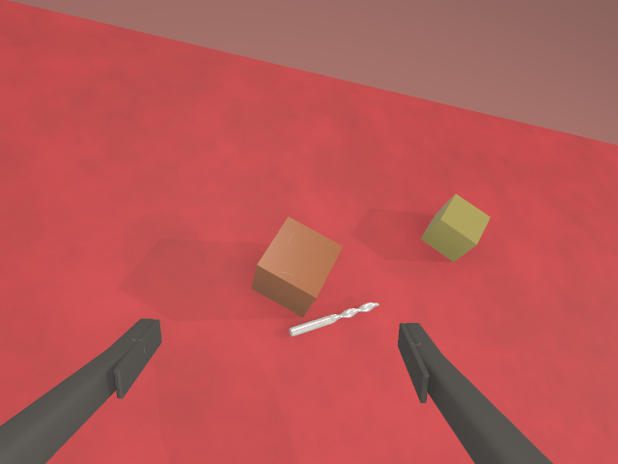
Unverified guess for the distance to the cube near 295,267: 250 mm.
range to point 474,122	433 mm
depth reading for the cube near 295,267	244 mm
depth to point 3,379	217 mm
